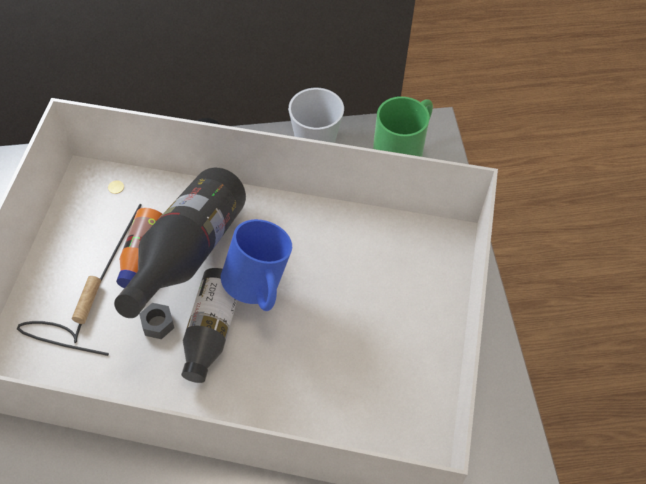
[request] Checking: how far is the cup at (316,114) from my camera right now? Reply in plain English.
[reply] The cup at (316,114) sits 122.1 centimetres from the camera.
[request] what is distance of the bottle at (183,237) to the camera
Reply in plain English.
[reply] Seen from the camera, the bottle at (183,237) lies at a depth of 95.8 centimetres.
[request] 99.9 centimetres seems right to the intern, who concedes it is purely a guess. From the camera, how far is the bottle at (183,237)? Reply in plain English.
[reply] Along the camera's viewing axis, the bottle at (183,237) is 95.8 centimetres out.
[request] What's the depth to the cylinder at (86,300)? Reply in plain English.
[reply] The z-distance from the camera to the cylinder at (86,300) is 105.6 centimetres.
